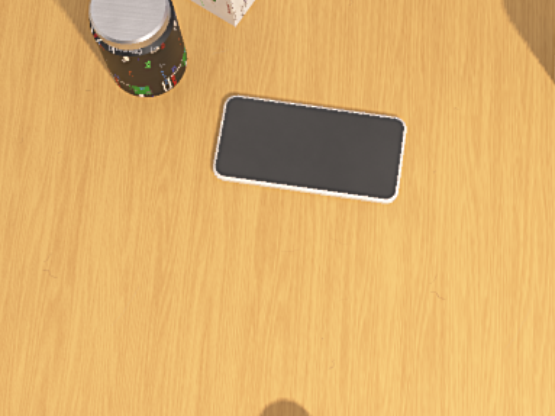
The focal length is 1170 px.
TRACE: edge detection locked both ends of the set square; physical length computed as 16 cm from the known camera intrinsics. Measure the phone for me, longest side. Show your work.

Distance from the camera ≈ 95.0 cm
Opposite edges: (219, 135), (402, 162)
Apparent size = √((402 - 219)² + (162 - 135)²) = 185 px
True size = distance from the camera × apparent size / focal length = 95.0 × 185 / 1170 = 15.0 cm
